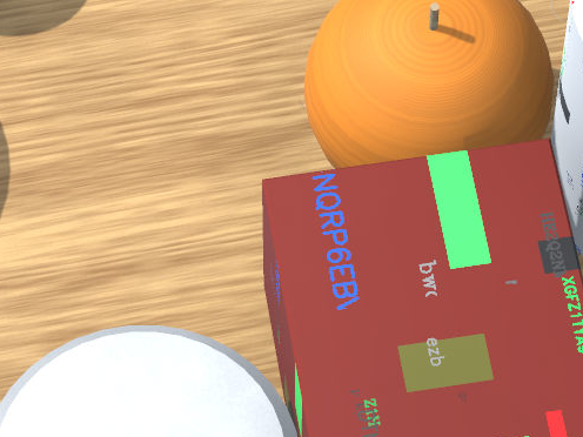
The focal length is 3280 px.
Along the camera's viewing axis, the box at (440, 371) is 84.4 centimetres out.
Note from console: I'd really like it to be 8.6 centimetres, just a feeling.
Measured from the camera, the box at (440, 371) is 84.4 centimetres away.
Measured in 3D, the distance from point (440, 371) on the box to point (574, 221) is 8.9 centimetres.
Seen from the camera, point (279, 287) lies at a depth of 86.6 centimetres.
